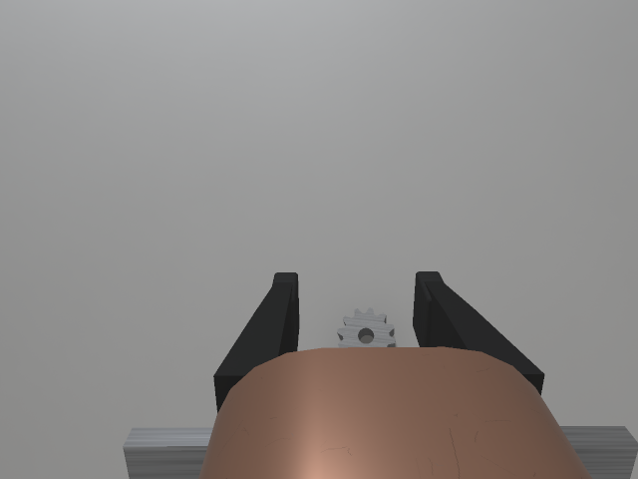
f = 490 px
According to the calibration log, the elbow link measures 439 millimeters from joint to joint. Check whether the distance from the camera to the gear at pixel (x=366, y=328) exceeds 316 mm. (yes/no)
No.
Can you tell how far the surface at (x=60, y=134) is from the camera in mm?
346 mm.
